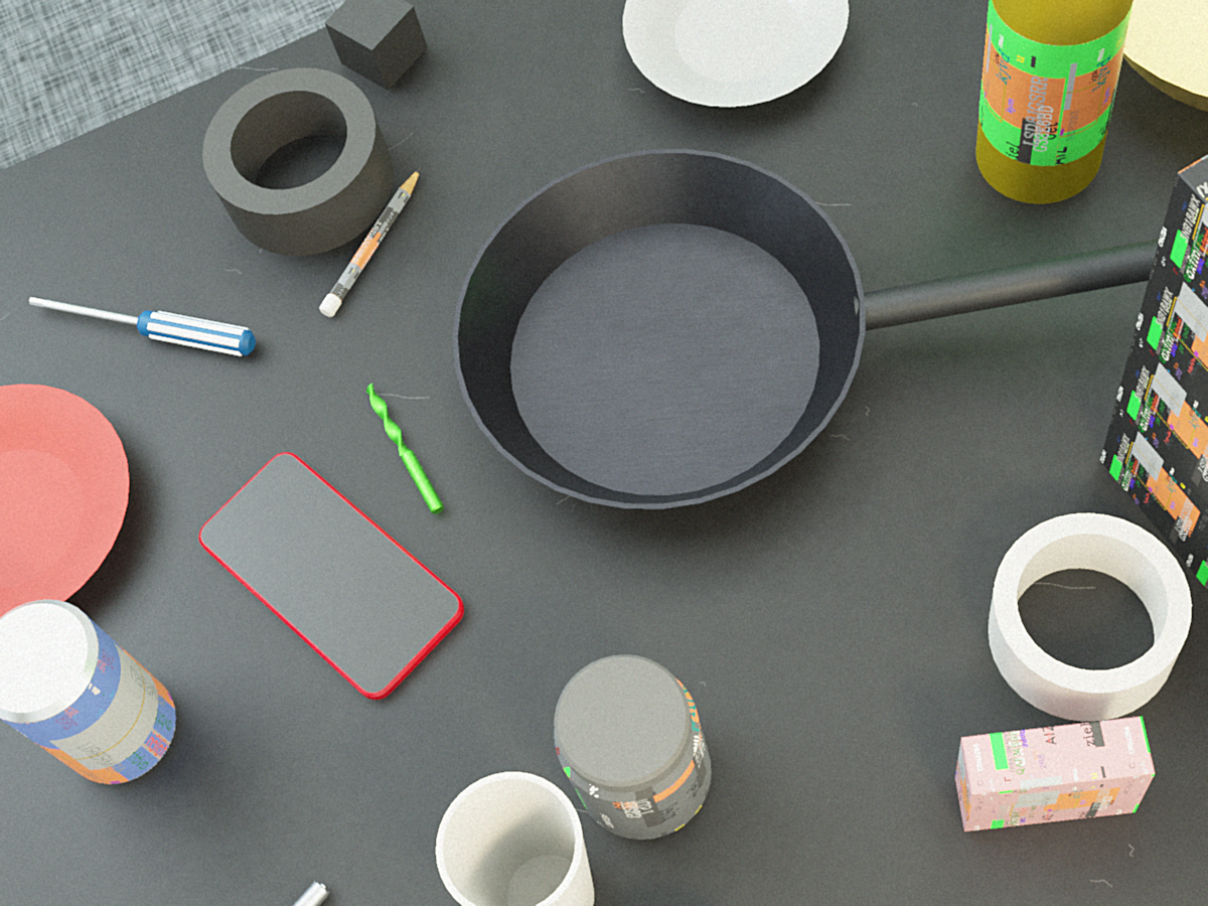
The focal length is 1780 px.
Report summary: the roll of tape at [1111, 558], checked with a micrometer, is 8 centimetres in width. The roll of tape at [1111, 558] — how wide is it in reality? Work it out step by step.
Actual size ~ 8.0 cm (as stated)
Answer: 8.0 cm
